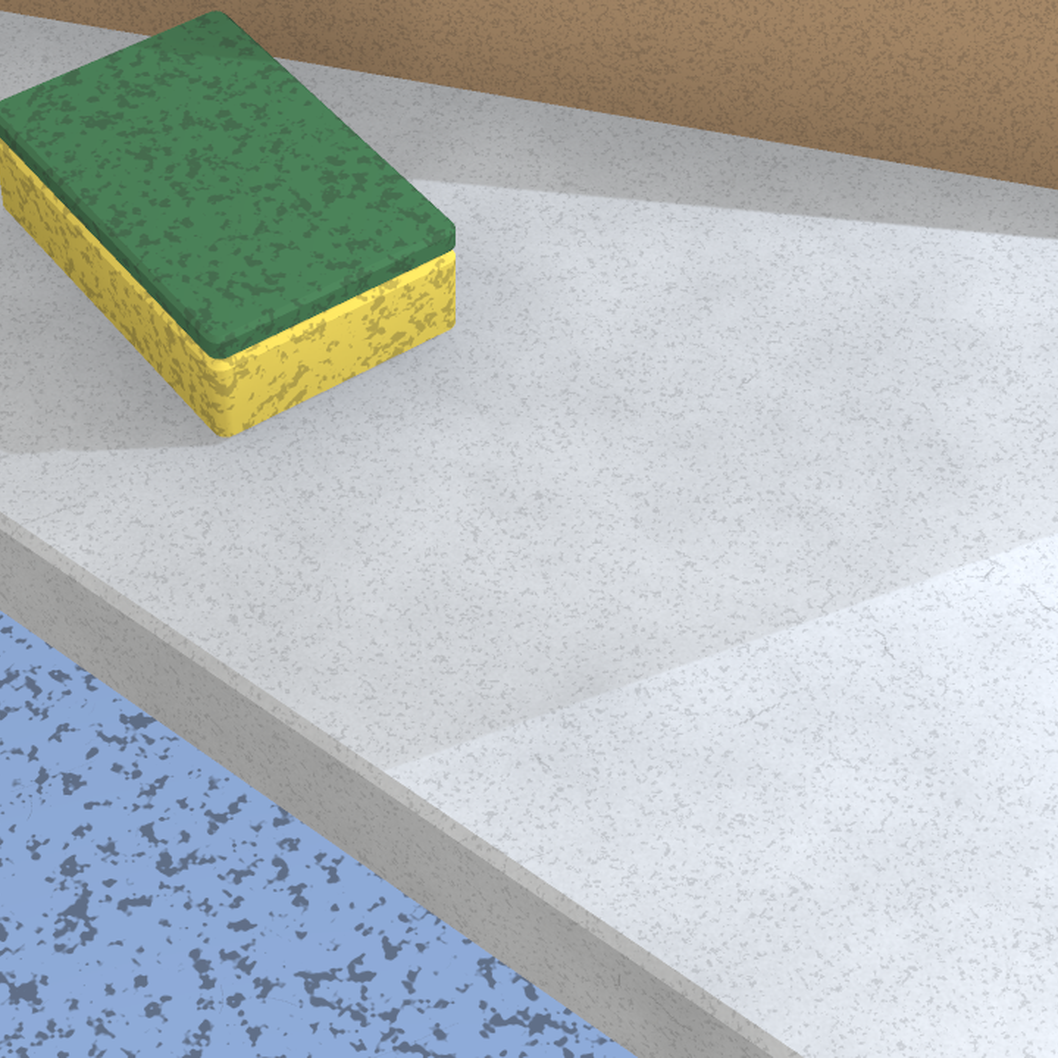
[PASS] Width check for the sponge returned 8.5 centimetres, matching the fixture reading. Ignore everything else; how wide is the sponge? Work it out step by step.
Actual size = 8.5 cm, as given
Answer: 8.5 cm
